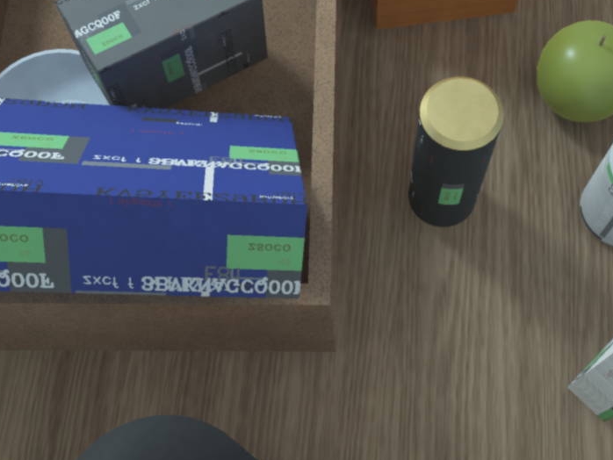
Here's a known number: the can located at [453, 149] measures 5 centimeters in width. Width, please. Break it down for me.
Physical size = 5.0 cm (as stated)
No estimate is needed, so the answer is 5.0 cm.
